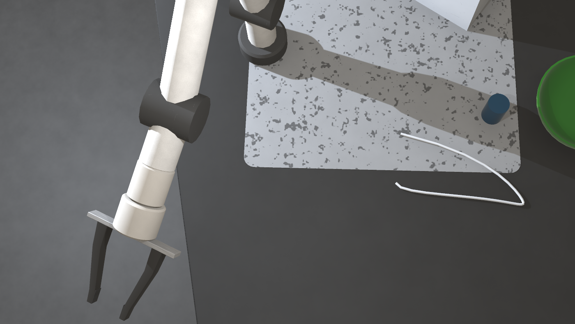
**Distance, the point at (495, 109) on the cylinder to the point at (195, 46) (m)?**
About 0.505 m

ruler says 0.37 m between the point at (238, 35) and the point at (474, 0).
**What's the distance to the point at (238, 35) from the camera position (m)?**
About 1.167 m

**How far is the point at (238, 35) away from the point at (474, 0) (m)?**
0.37 m

